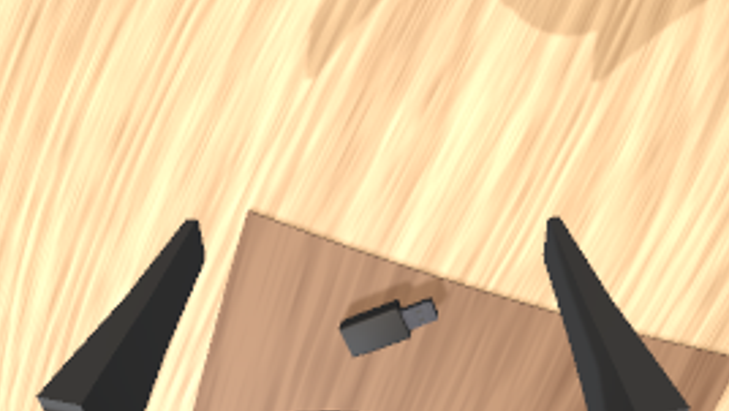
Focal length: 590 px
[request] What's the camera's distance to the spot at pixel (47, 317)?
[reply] 245 millimeters
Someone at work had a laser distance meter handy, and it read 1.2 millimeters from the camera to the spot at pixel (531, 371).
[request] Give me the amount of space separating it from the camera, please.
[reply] That 1.2 millimeters doesn't fit this picture. I'd estimate 225 millimeters.
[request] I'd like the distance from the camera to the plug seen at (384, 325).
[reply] 216 millimeters
